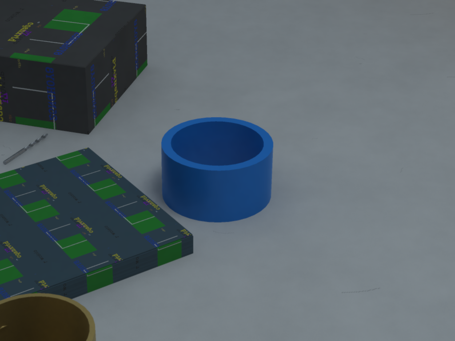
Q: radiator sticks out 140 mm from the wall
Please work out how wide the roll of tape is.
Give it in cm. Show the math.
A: Depth: about 85.5 cm
Endpoints: (161, 169), (272, 169)
Size in pixels = 272 - 161 = 111 px
Focal length: about 1060 px
Real size = depth * size in pixels / focal length = 85.5 * 111 / 1060 = 9.0 cm
